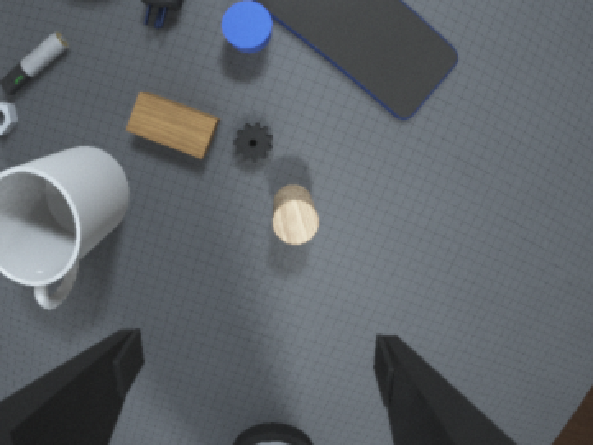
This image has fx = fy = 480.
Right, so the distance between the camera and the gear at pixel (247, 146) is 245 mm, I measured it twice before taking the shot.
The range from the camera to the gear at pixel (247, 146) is 245 mm.
